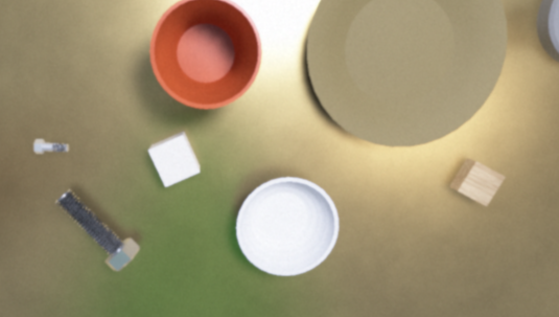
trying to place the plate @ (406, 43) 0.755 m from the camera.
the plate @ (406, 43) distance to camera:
0.501 m.
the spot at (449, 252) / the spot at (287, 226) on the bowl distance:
0.174 m.
